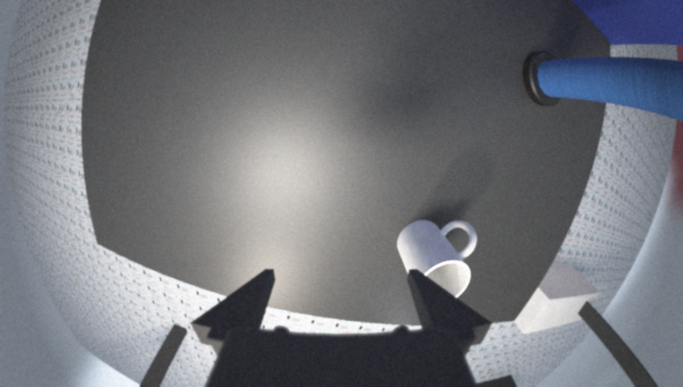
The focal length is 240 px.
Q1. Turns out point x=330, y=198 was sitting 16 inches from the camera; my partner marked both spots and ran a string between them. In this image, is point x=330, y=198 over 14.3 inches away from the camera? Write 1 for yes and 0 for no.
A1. 1

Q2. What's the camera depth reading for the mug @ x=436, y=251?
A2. 12.9 inches

